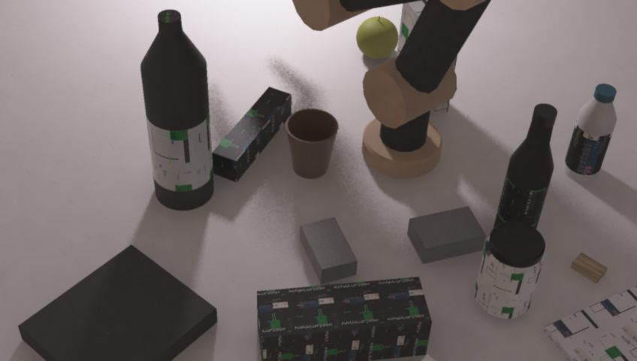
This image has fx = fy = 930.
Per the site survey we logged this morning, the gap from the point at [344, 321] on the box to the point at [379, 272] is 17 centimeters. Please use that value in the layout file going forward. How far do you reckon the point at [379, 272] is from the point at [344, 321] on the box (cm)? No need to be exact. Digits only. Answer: 17
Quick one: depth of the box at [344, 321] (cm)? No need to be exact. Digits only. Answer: 117
